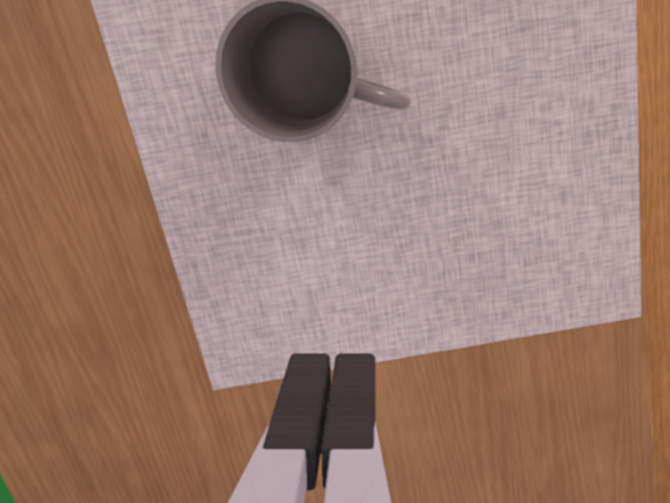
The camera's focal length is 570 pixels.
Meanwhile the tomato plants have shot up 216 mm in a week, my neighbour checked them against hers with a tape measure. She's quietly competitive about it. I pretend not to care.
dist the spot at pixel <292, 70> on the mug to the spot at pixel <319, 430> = 330 mm
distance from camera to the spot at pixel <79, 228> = 446 mm
